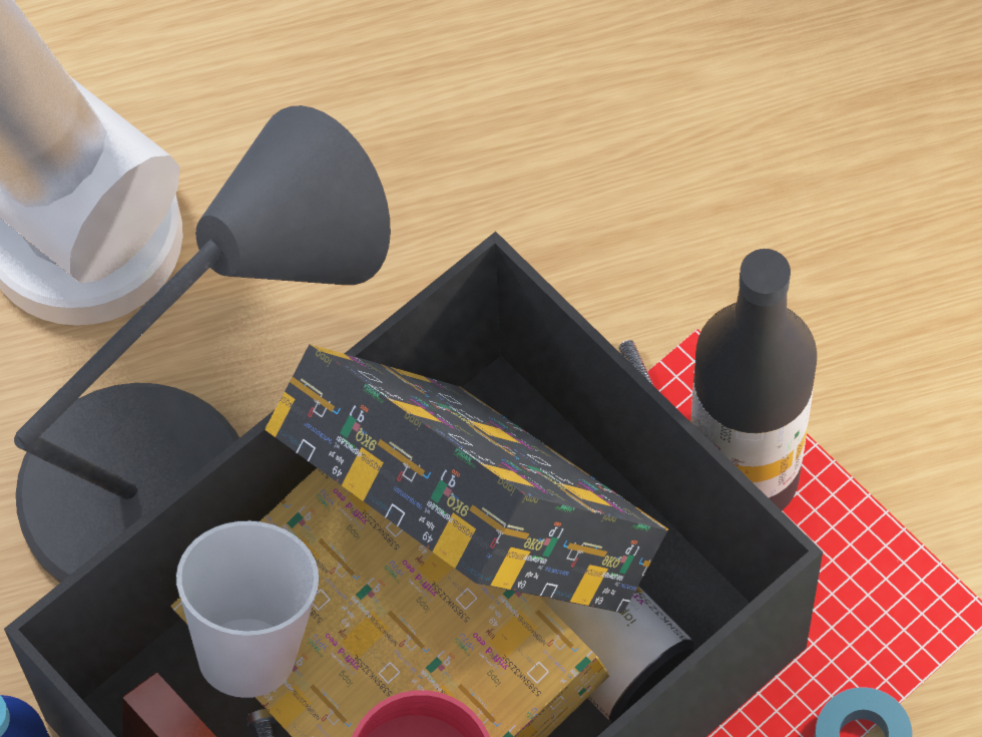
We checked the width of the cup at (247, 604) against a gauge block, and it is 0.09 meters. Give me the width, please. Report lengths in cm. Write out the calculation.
Real size ≈ 9.0 cm (from the question)
There's nothing to calculate: the width is 9.0 cm.
